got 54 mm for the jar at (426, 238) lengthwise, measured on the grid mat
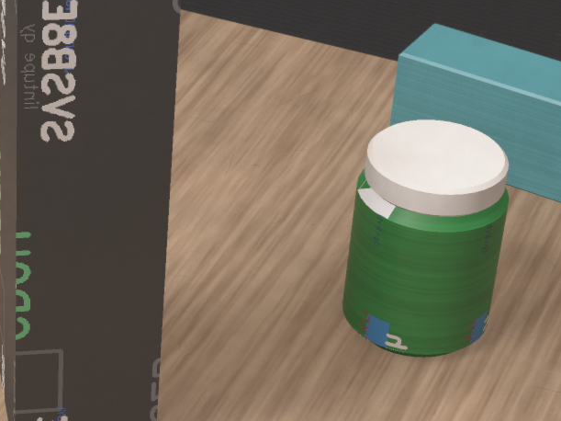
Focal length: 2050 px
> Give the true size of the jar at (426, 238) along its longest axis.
54 mm
